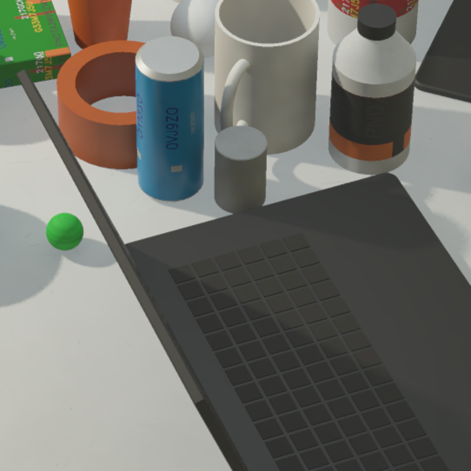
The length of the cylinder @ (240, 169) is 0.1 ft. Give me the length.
0.1 ft
